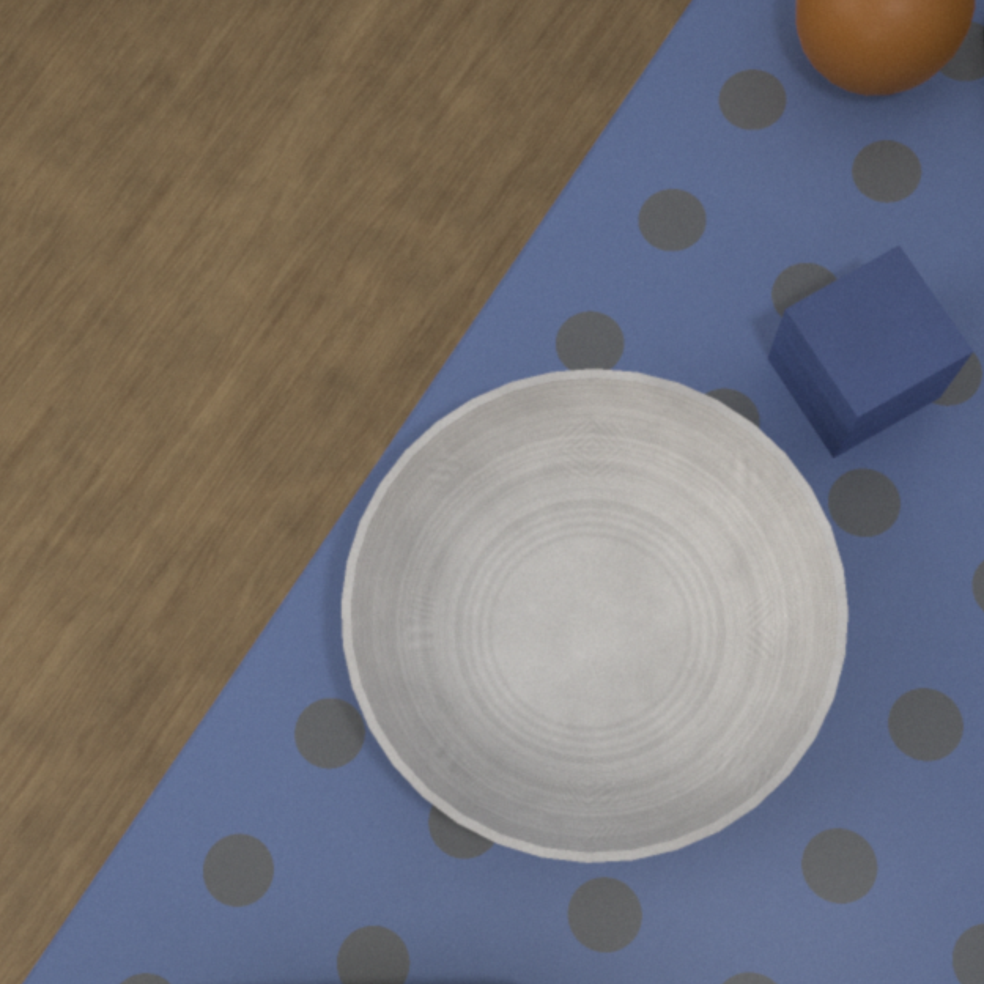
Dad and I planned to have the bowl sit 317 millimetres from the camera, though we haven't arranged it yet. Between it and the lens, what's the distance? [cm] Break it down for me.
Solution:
Actual span ≈ 15.7 cm
Edges: (369, 503), (819, 727)
Apparent span = sqrt((819 - 369)^2 + (727 - 503)^2) = 503 px
Focal length ≈ 1470 px
Distance = focal length * actual span / apparent span = 1470 * 15.7 / 503 = 45.9 cm
